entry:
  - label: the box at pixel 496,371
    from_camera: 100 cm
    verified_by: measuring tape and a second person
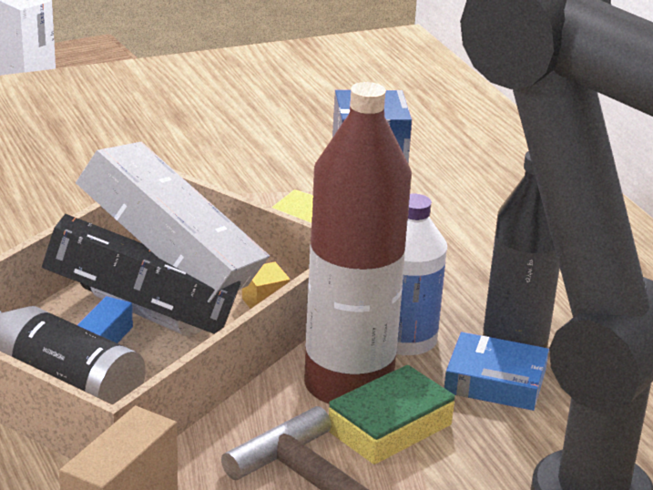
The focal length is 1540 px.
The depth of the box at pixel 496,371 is 100 cm.
